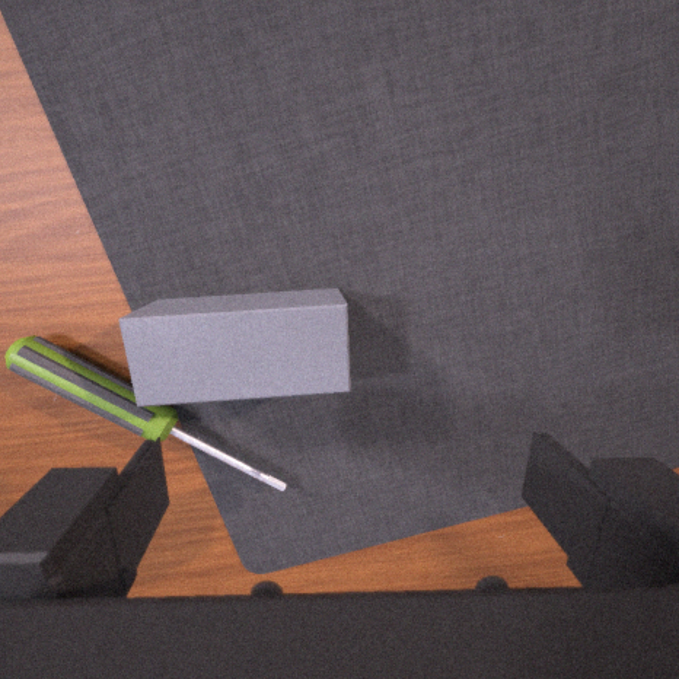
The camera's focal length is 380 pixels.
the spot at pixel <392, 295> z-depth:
0.17 m
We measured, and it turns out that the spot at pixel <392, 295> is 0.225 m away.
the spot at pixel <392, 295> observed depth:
0.225 m
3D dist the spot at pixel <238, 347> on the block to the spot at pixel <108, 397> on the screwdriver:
0.092 m
